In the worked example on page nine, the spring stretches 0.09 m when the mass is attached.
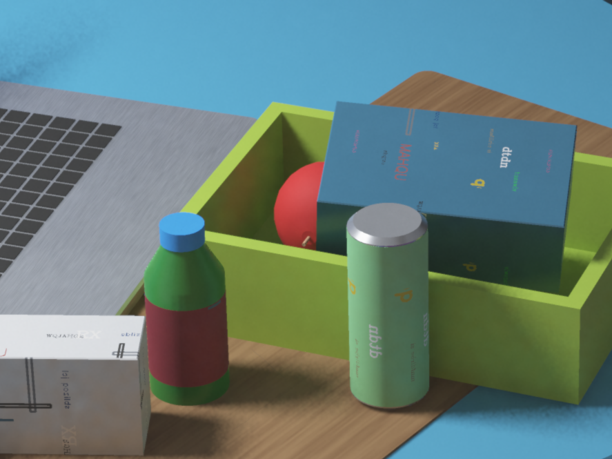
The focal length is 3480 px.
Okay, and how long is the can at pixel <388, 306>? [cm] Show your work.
Depth ≈ 230.6 cm
Endpoints: (386, 203), (391, 409)
Span in pixels = sqrt((391 - 386)^2 + (409 - 203)^2) = 206 px
True span = depth * span in pixels / focal length = 230.6 * 206 / 3480 = 13.7 cm
